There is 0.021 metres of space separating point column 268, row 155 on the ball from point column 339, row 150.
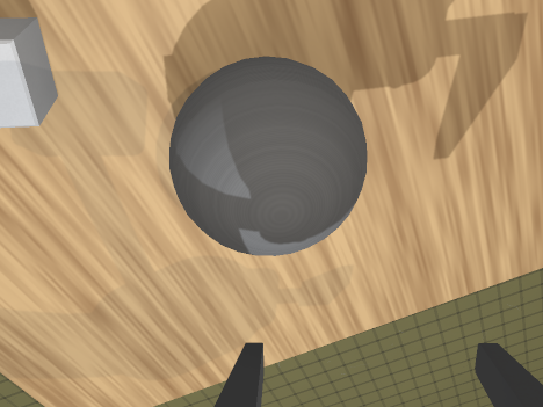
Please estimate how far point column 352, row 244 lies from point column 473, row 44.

It comes to 0.099 metres.

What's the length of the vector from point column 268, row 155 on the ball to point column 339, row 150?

Straight line: 0.021 metres.

